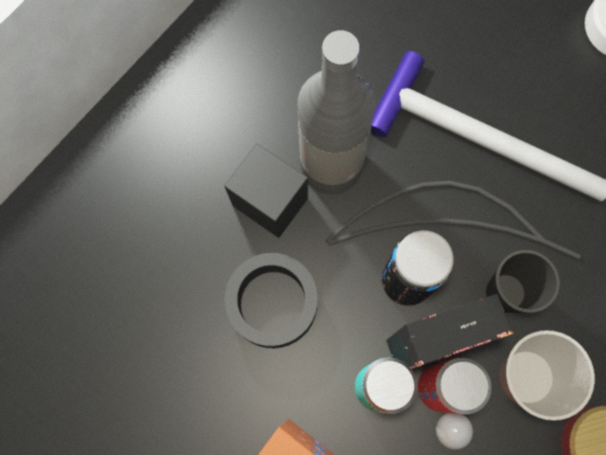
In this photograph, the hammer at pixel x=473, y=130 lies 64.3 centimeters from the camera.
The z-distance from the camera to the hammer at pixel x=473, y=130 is 64.3 centimeters.
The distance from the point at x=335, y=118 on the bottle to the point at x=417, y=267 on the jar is 12.7 centimeters.
